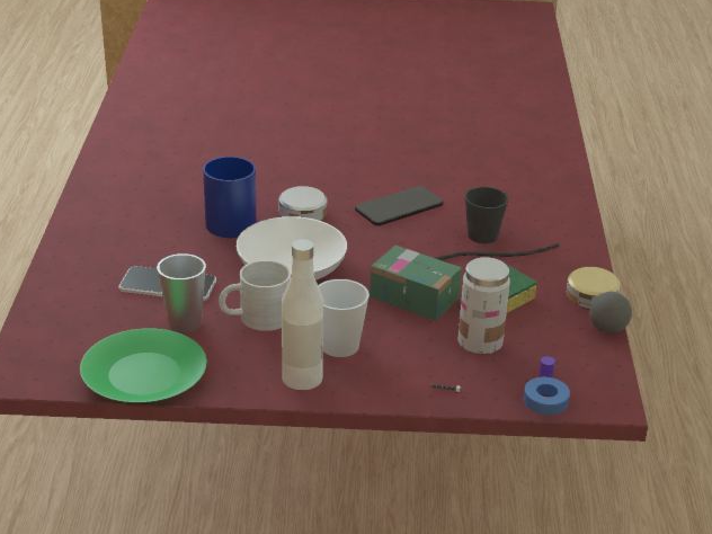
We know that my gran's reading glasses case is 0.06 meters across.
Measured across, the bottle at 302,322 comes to 0.06 meters.
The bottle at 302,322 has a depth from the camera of 1.88 meters.
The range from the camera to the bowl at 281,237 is 2.26 meters.
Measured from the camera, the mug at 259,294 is 2.03 meters away.
